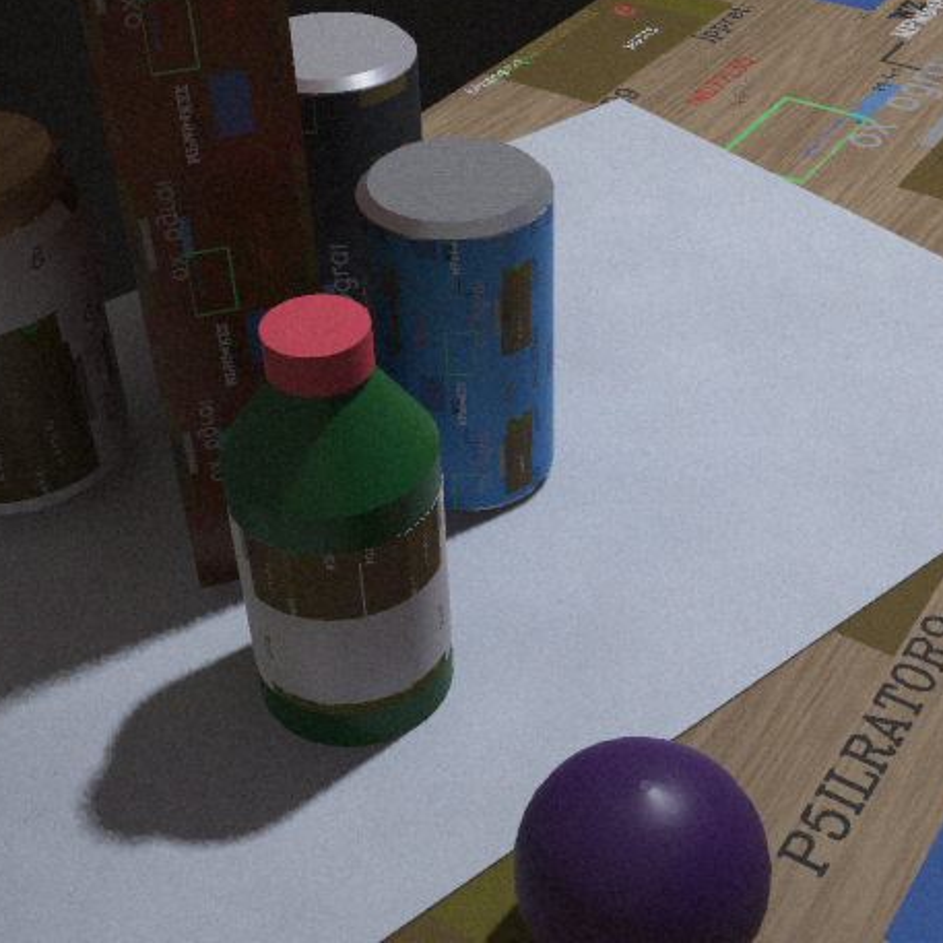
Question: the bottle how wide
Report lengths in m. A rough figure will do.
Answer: 0.06

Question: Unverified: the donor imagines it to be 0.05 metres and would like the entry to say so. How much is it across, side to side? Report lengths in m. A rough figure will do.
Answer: 0.06

